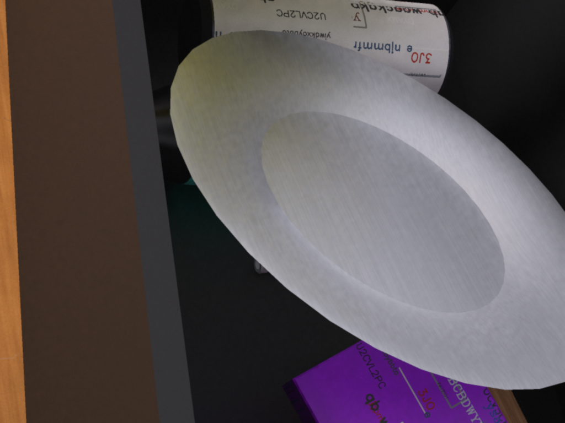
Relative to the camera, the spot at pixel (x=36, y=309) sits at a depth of 46.2 cm.
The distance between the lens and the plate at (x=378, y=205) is 45.2 cm.
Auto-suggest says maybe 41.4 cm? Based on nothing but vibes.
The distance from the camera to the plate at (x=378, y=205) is 45.2 cm.
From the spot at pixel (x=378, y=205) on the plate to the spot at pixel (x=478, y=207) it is 6.4 cm.
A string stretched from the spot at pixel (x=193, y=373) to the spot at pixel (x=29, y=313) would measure 8.4 cm.
